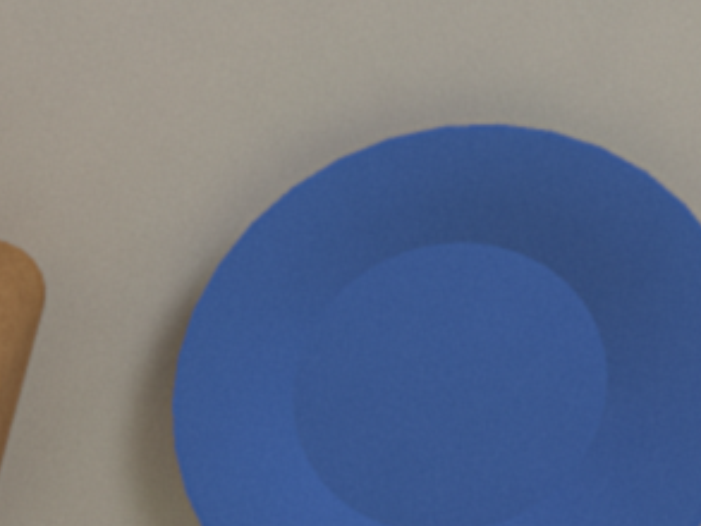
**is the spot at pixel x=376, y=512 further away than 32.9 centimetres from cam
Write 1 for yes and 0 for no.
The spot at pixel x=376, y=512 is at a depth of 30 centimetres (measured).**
0

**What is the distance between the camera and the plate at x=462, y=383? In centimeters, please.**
29.2 centimetres.

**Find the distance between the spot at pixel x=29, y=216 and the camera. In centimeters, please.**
That's 25.8 centimetres.

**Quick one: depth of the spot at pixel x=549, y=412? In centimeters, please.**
30 centimetres.

